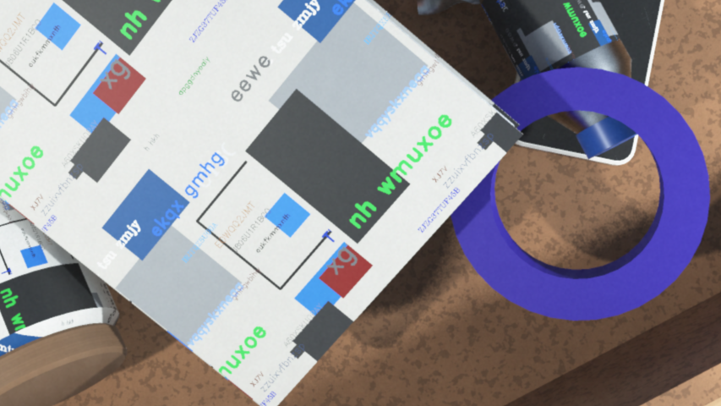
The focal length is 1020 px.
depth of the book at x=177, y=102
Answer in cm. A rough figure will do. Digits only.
43
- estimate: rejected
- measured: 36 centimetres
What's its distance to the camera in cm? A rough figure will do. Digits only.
36
